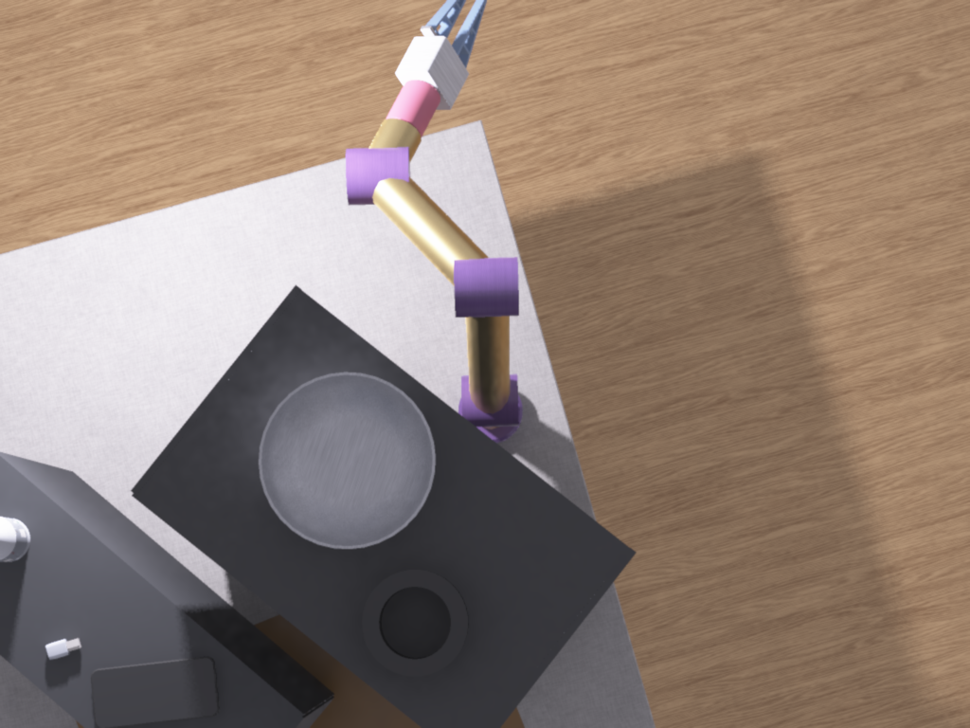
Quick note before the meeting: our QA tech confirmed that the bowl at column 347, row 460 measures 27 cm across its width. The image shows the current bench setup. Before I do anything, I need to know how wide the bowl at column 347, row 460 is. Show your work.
Physical size ~ 27.0 cm (given)
Answer: 27.0 cm
